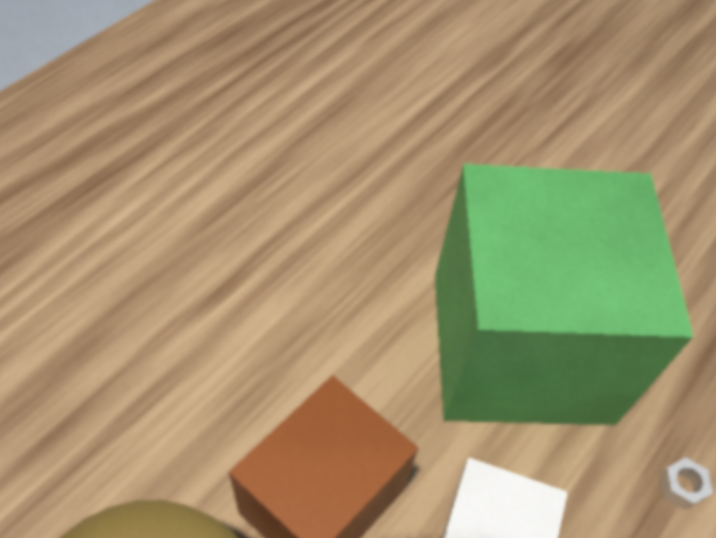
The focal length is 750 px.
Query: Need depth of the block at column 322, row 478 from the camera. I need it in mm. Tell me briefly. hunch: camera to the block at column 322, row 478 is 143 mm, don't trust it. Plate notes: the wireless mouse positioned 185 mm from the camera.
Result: 189 mm or so.
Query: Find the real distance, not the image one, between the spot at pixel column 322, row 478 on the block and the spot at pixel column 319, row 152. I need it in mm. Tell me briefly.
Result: Looks like 152 mm.
